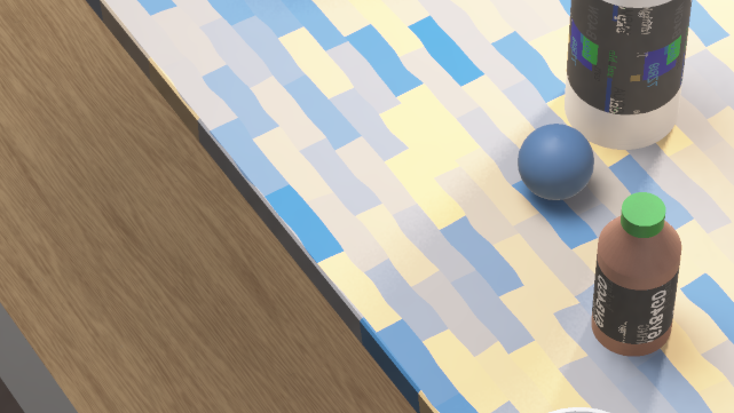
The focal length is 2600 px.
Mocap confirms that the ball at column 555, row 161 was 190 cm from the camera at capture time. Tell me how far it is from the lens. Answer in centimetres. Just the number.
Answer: 190
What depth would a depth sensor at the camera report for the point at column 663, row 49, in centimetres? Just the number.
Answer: 189
